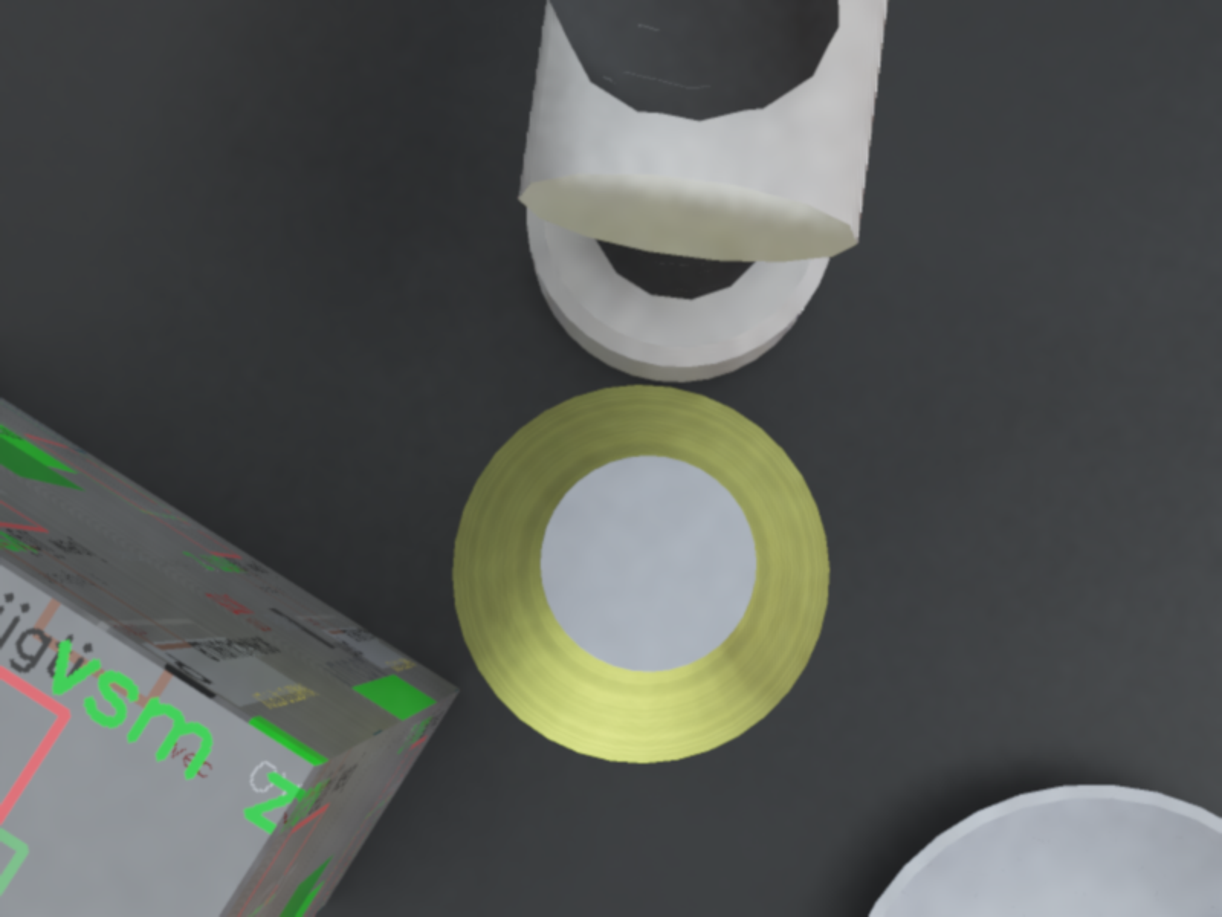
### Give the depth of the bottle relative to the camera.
0.239 m.

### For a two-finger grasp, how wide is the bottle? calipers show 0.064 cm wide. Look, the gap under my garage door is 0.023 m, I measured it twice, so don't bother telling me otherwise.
That 0.064 cm doesn't fit this picture. I'd estimate 0.064 m.

